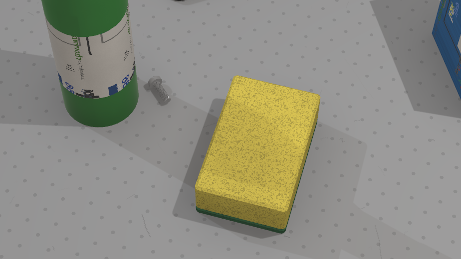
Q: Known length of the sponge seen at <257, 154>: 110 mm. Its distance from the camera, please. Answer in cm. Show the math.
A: Actual size = 11.0 cm (as stated)
Edge pixels: (236, 221), (276, 84)
Size in pixels = √((276 - 236)² + (221 - 84)²) = 143 px
Focal length ≈ 1060 px
Distance = focal length · actual size / size in pixels = 1060 · 11.0 / 143 = 81.5 cm
